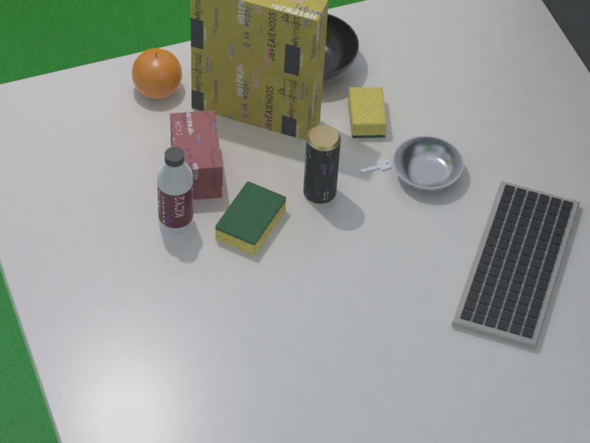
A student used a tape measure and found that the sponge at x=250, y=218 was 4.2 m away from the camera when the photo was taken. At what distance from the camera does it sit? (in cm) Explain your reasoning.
Depth ≈ 420.0 cm (your figure)
There's nothing to calculate: the depth is 420.0 cm.
